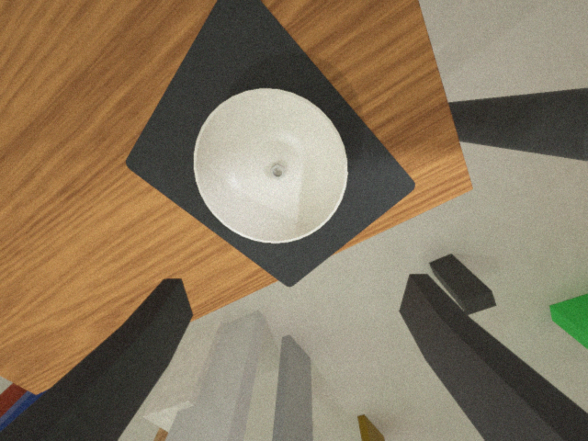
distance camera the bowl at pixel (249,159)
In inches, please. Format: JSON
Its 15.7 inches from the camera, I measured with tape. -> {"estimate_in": 15.7}
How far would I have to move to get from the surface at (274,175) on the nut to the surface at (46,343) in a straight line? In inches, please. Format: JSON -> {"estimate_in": 35.7}
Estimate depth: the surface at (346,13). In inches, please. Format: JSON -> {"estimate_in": 12.3}
